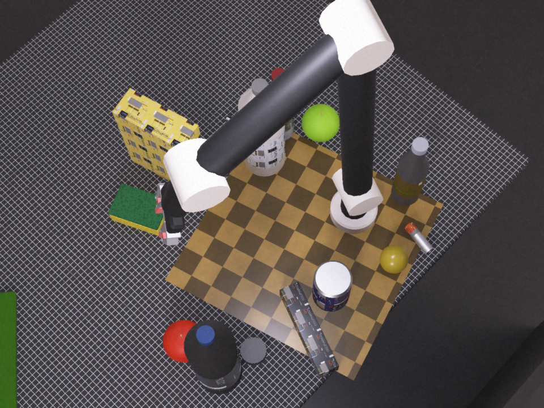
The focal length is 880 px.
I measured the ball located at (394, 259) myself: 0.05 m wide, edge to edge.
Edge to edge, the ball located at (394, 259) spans 0.05 m.
